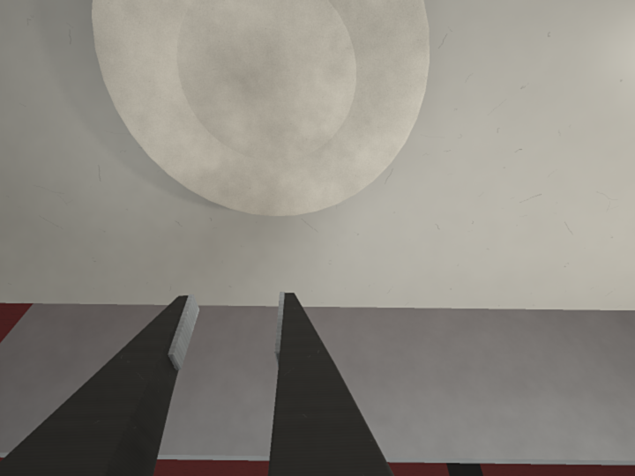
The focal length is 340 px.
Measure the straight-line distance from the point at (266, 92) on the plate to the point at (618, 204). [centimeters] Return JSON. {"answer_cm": 37.7}
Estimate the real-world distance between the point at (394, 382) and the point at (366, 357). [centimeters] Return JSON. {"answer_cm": 6.7}
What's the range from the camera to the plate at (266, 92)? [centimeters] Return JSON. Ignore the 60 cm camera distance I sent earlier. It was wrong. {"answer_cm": 28.3}
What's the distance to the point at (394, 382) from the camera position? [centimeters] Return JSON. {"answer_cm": 61}
